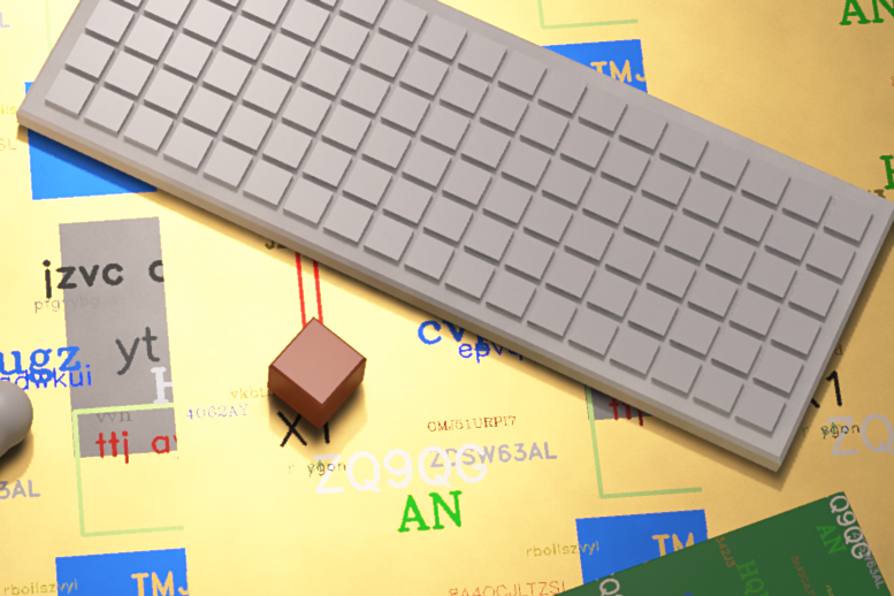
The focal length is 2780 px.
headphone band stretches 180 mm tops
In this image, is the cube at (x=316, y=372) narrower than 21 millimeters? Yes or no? no
